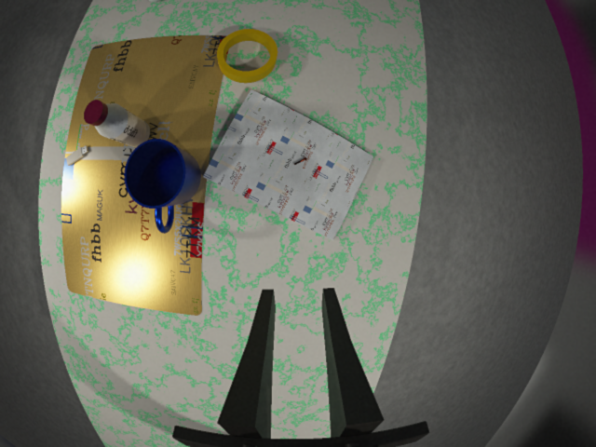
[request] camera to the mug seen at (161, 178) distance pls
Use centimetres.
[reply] 34.3 cm.
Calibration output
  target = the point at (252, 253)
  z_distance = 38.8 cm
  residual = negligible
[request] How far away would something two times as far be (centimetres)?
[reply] 77.6 cm.
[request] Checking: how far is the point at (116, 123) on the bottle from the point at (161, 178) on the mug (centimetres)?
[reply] 12.2 cm.
